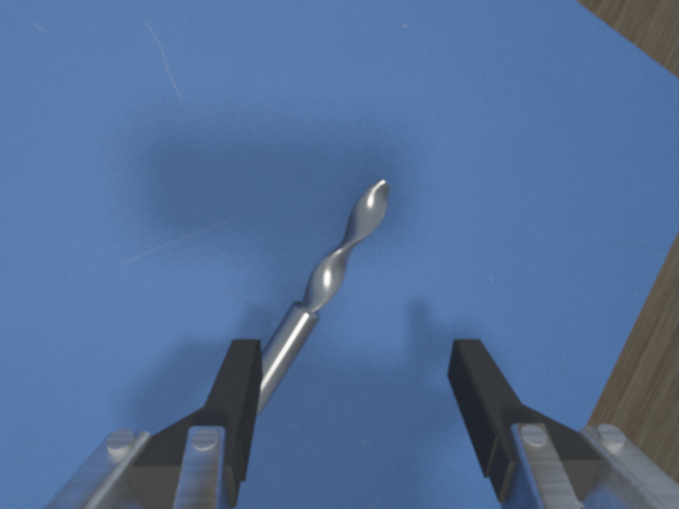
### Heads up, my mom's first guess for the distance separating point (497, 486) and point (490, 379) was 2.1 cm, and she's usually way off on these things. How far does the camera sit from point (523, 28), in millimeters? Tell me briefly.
Point (523, 28) sits about 162 mm away.

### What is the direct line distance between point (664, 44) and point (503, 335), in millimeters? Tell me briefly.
Straight line: 1293 mm.

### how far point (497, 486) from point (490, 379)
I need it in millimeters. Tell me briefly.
Around 22 mm, point to point.

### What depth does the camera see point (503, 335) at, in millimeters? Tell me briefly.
About 190 mm.

